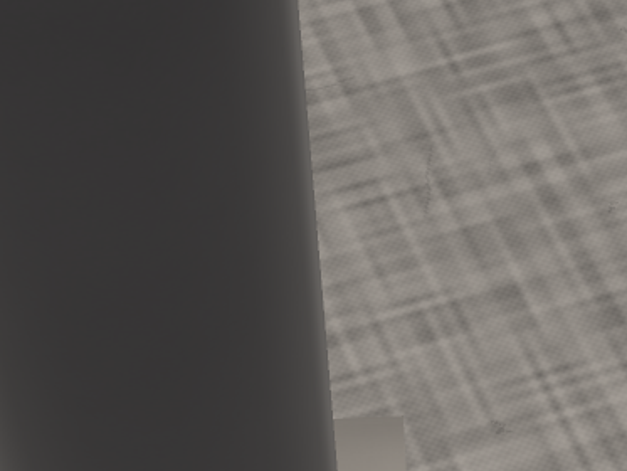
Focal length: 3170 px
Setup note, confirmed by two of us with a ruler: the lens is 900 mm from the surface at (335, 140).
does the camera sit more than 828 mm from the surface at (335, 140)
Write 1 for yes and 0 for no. 1
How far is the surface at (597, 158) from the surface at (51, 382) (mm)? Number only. 461
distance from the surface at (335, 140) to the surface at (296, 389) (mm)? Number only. 428
